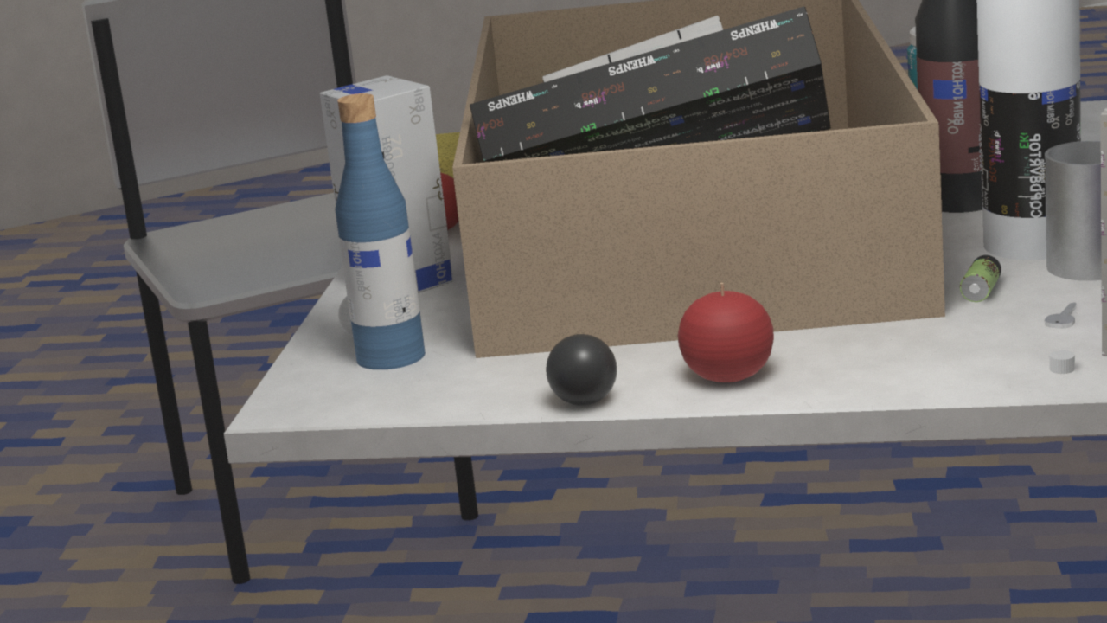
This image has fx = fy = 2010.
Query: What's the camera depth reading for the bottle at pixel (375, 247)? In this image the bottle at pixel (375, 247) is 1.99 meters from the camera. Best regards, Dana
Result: The camera sees the bottle at pixel (375, 247) at a depth of 1.99 meters.
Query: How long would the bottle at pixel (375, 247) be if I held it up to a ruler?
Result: The true length of the bottle at pixel (375, 247), not its pixel size, is 0.28 meters.
